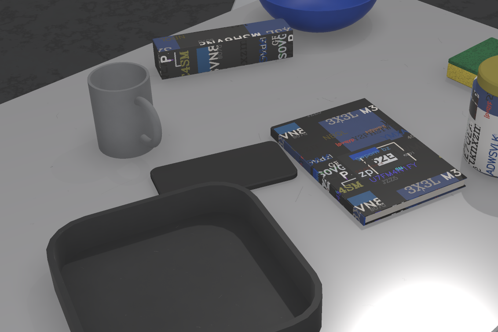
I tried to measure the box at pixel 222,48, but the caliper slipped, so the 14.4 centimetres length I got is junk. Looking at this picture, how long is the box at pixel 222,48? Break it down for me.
Depth ≈ 108.3 cm
Edges: (154, 59), (292, 36)
Span in pixels = √((292 − 154)² + (59 − 36)²) = 140 px
Focal length ≈ 810 px
Physical span = depth × span in pixels ÷ focal length = 108.3 × 140 ÷ 810 = 18.7 cm
